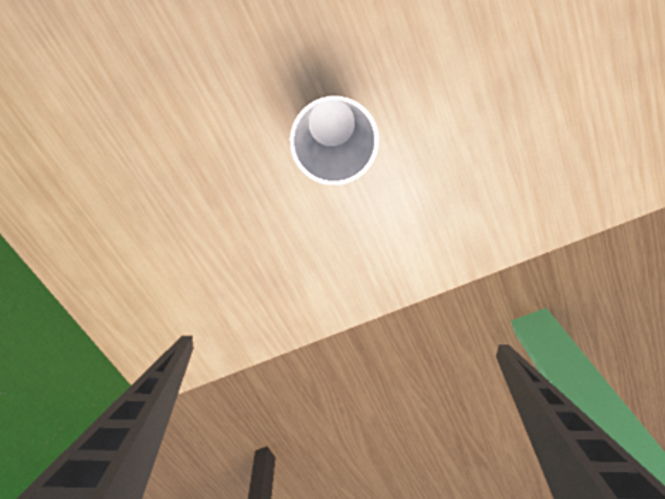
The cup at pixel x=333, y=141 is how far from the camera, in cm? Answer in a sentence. The camera sees the cup at pixel x=333, y=141 at a depth of 51.1 centimeters.
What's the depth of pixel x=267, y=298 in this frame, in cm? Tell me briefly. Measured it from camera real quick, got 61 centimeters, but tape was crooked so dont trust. The depth at pixel x=267, y=298 is 60.9 centimeters.
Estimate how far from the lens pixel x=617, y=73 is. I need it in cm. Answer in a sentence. Seen from the camera, pixel x=617, y=73 lies at a depth of 49.1 centimeters.
